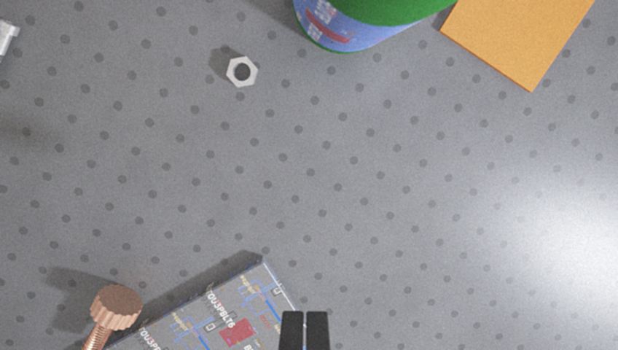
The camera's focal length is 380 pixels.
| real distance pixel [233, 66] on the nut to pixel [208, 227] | 11 cm. |
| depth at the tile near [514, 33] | 23 cm. |
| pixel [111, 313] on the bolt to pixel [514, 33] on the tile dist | 30 cm. |
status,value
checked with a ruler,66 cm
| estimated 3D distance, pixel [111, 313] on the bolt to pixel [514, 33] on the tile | 66 cm. |
